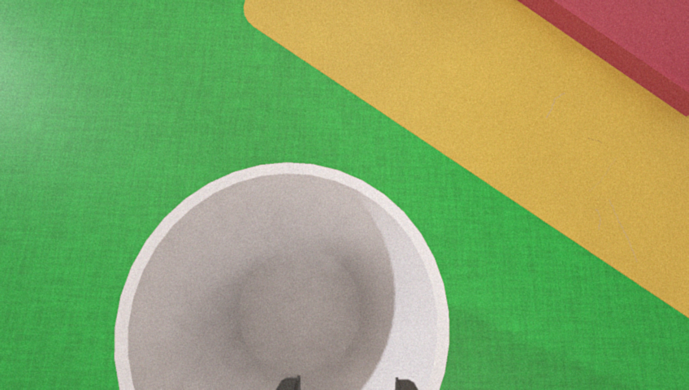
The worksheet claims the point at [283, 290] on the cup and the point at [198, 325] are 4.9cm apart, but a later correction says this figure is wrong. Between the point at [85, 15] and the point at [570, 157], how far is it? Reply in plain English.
Around 25.5cm.
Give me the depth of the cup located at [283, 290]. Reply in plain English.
That's 16.7cm.
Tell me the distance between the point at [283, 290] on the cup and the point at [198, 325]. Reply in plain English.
It comes to 4.5cm.
